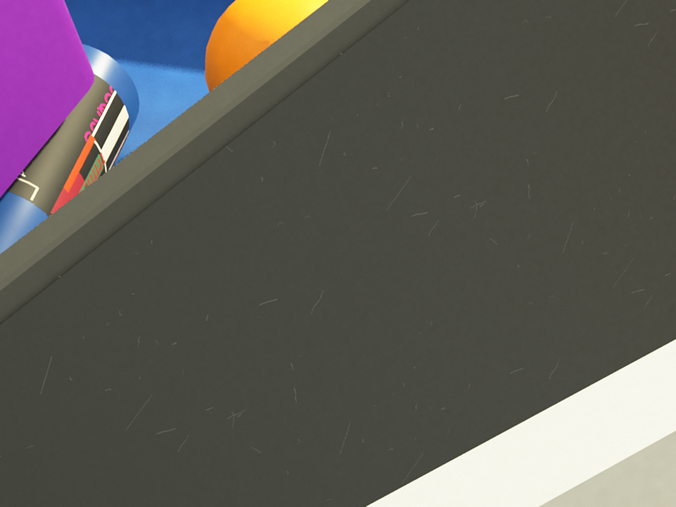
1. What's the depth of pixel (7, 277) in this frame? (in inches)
26.3
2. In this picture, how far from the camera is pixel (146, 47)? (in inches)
60.4
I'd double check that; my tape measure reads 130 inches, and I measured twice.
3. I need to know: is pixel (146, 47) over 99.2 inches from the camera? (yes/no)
Yes.
